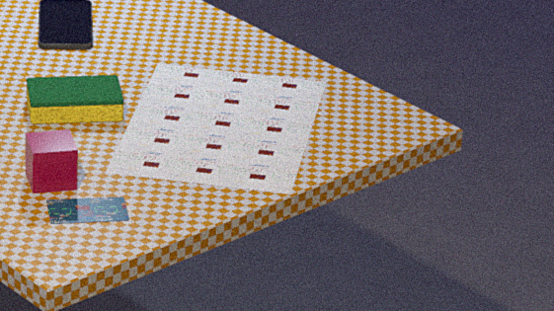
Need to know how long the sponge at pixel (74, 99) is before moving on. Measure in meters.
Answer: 0.11 m
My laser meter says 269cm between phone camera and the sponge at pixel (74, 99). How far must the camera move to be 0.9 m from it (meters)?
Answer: 1.79 m
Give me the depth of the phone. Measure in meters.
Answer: 2.93 m
